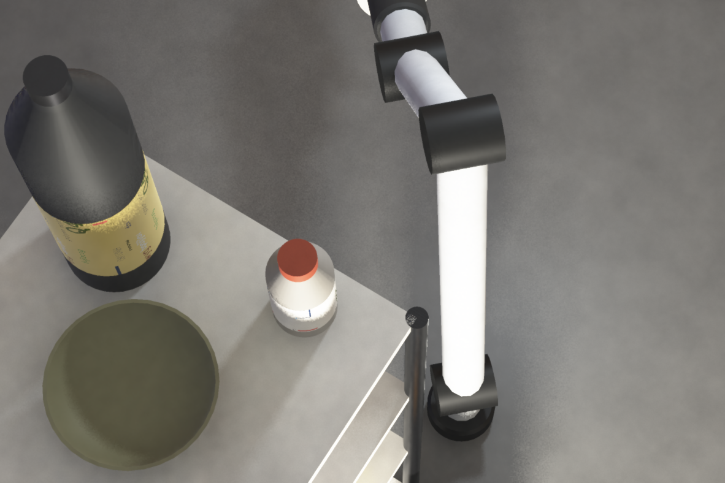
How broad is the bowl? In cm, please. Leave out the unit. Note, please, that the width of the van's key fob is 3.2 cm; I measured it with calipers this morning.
13.7

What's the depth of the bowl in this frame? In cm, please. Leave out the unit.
137.1

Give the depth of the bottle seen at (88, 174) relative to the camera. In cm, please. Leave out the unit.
118.4

